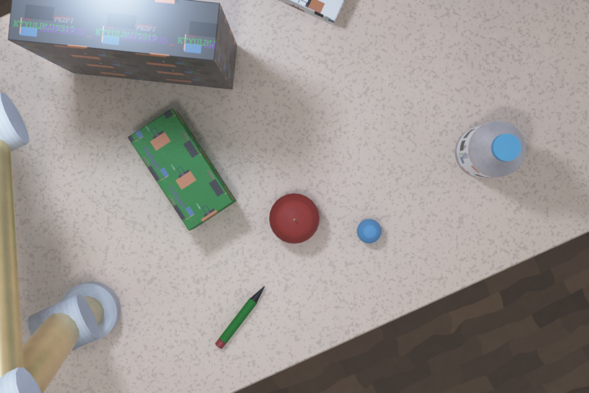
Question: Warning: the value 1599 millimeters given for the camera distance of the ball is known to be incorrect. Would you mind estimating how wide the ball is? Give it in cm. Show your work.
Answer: Depth ≈ 121.9 cm
Edges: (357, 231), (381, 231)
Size in pixels = 381 − 357 = 24 px
Focal length ≈ 1000 px
Real size = depth × size in pixels ÷ focal length = 121.9 × 24 ÷ 1000 = 2.9 cm
